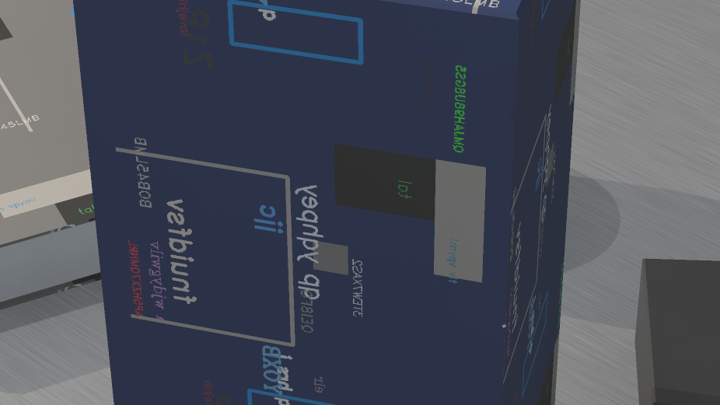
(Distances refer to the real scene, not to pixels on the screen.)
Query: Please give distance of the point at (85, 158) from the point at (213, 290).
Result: Around 177 millimetres.
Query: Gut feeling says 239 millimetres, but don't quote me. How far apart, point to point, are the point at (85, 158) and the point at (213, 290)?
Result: Straight line: 177 millimetres.
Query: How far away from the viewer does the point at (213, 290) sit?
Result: The depth is 447 millimetres.
